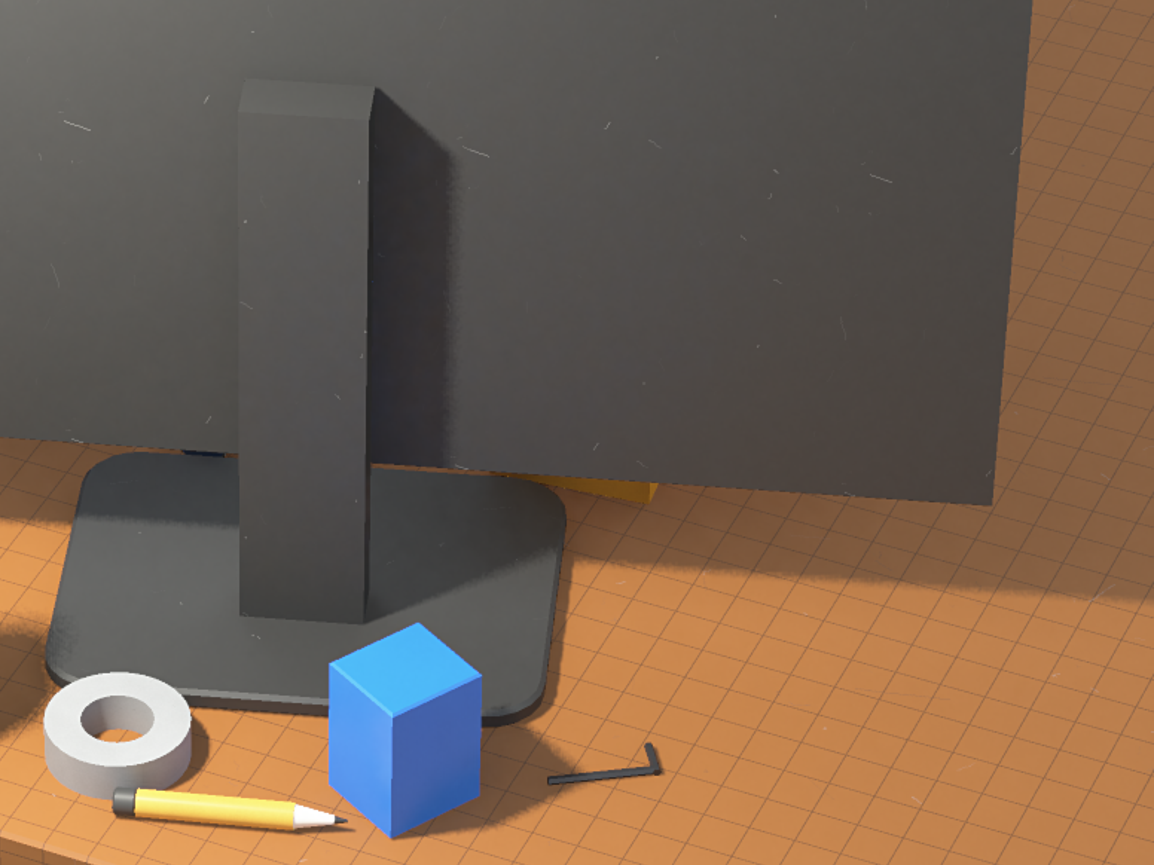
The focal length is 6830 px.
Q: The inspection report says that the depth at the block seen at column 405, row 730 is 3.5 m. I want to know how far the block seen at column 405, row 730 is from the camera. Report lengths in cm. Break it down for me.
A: Distance = 350.0 cm, as given
Answer: 350.0 cm
